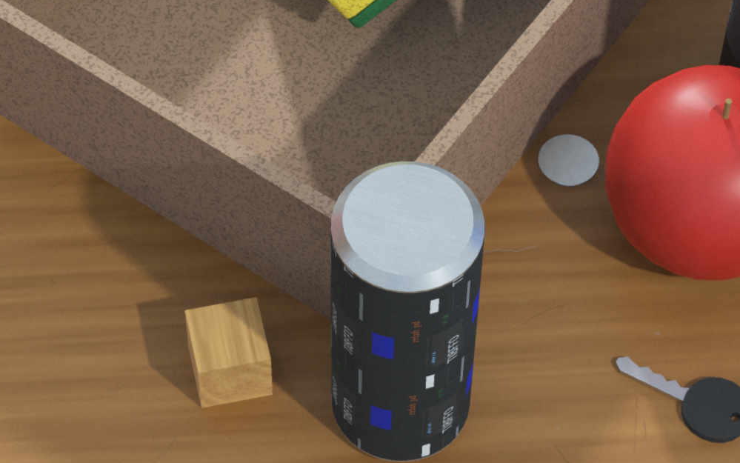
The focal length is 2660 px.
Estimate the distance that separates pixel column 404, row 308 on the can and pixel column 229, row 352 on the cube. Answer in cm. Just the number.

11.6

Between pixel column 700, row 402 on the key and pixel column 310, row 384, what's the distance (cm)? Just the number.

15

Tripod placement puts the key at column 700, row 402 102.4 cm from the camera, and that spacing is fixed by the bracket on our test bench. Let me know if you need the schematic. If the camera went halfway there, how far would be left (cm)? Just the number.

51.2

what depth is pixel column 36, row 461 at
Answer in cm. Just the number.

101.2

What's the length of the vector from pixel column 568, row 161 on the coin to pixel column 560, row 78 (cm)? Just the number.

3.4

